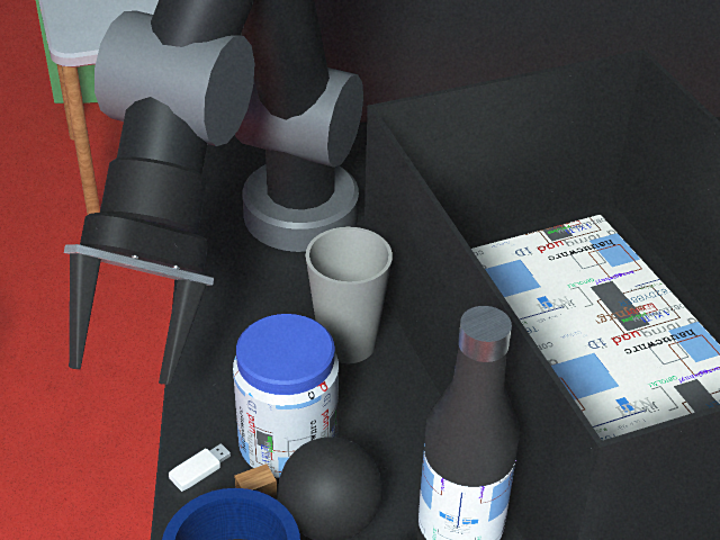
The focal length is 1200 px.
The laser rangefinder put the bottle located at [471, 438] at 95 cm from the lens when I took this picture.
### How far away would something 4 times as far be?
That comes to 380 cm.

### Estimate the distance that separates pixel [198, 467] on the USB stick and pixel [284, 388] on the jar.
I get 14.9 cm.

